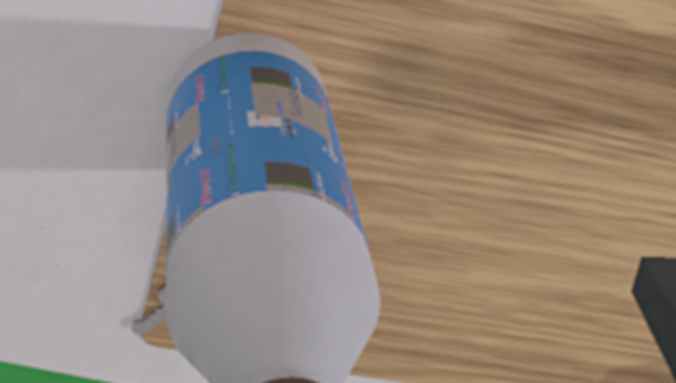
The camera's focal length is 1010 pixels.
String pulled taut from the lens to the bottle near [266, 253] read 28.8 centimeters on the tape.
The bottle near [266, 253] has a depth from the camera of 28.8 centimeters.
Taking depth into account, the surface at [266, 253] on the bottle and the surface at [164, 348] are 21.6 centimeters apart.
